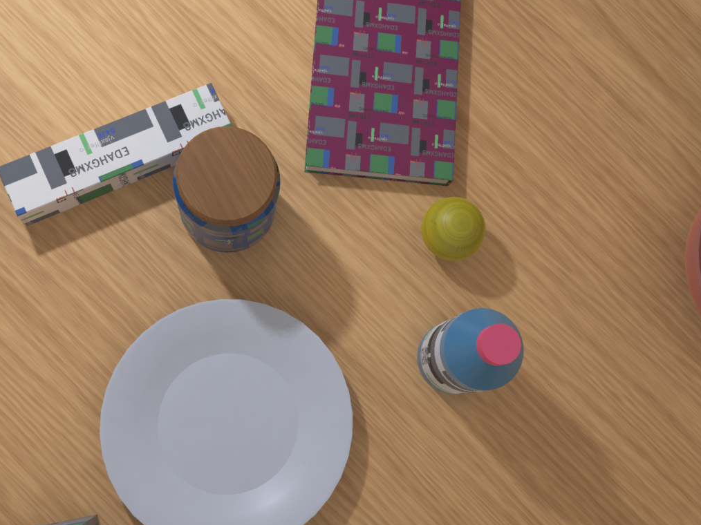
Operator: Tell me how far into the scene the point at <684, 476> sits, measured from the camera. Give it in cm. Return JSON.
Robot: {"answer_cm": 78.5}
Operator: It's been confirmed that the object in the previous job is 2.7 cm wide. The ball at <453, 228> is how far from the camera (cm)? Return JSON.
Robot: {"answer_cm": 74}
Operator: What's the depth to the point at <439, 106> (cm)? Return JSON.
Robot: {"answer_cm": 79.7}
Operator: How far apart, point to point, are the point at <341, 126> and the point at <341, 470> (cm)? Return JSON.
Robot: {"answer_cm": 30.2}
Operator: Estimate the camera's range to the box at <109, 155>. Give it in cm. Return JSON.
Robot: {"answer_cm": 73.1}
